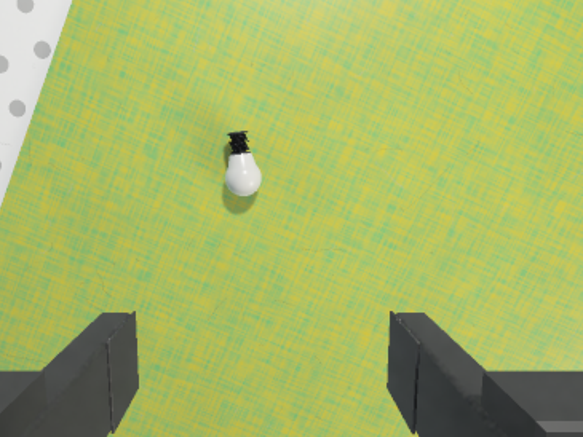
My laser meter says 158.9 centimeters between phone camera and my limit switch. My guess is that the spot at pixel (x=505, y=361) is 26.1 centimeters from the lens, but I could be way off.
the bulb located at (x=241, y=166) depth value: 31.6 centimeters
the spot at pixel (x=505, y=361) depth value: 35.7 centimeters
